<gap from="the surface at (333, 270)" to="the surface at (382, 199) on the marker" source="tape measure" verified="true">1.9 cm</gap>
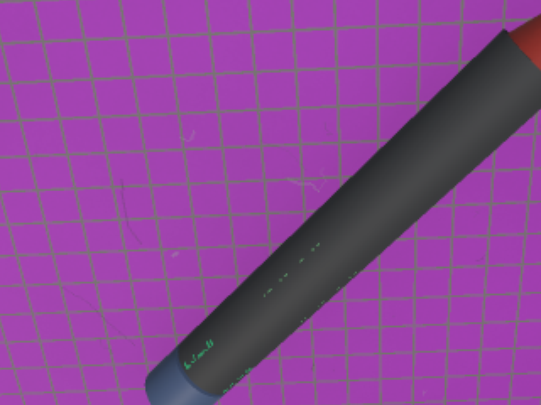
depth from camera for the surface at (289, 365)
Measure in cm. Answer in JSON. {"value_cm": 20}
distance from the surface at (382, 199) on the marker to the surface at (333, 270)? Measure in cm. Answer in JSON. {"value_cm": 1.9}
